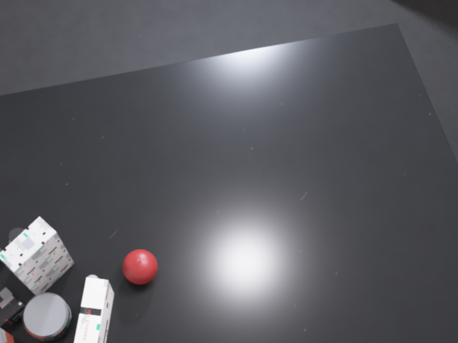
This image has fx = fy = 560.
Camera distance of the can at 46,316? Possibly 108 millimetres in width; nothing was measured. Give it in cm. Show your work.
True size ≈ 8.3 cm
Endpoints: (29, 333), (63, 300)
Apparent size = √((63 - 29)² + (333 - 300)²) = 47 px
Distance = focal length · true size / apparent size = 560 · 8.3 / 47 = 98.9 cm
